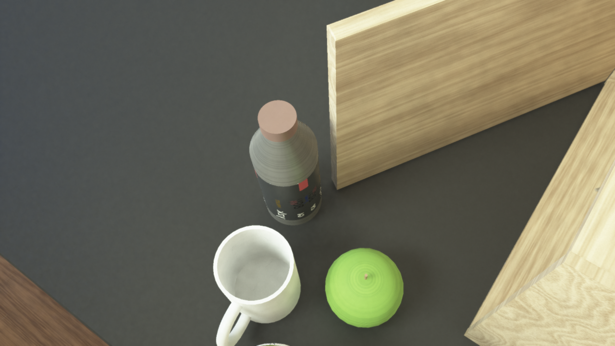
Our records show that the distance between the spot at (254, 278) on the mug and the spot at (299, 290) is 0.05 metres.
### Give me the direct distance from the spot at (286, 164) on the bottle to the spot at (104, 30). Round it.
0.39 metres

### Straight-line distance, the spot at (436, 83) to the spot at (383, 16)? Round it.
0.12 metres

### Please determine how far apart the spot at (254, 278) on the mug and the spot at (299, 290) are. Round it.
0.05 metres

